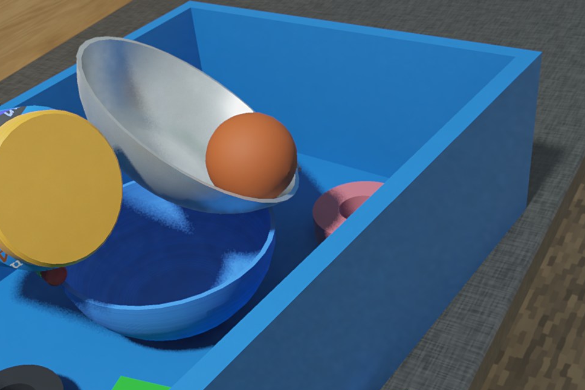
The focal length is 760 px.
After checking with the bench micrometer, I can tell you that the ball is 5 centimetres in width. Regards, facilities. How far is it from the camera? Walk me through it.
Real size = 5.0 cm (as stated)
Edge pixels: (209, 141), (296, 168)
Size in pixels = √((296 − 209)² + (168 − 141)²) = 91 px
Depth = focal length × real size / size in pixels = 760 × 5.0 / 91 = 41.8 cm
